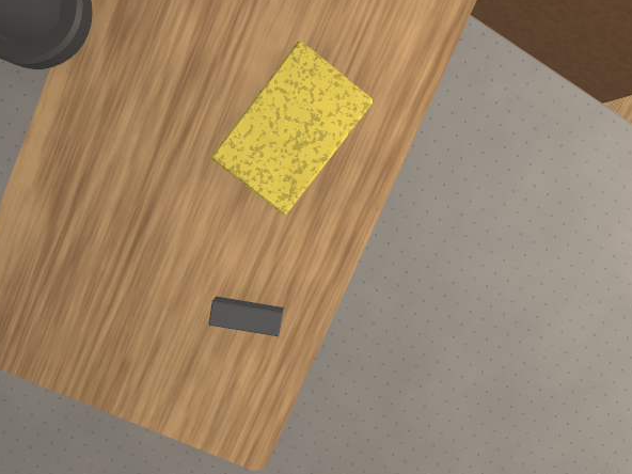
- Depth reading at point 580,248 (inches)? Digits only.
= 16.8
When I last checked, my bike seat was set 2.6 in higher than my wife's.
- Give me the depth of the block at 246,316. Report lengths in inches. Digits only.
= 16.1
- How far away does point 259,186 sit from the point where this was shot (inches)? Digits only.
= 15.2
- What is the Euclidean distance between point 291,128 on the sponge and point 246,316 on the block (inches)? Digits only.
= 5.9
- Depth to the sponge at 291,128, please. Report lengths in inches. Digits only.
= 15
